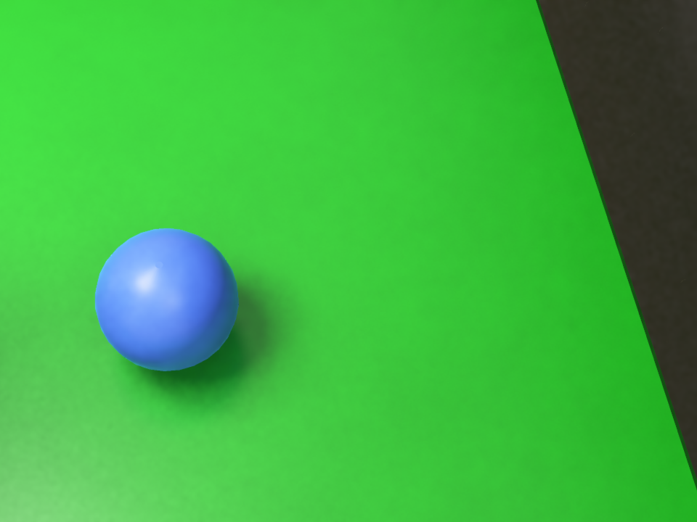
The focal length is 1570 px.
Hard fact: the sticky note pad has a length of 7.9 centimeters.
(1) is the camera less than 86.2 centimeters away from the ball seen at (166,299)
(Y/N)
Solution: Y
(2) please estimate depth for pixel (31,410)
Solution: around 63 centimeters
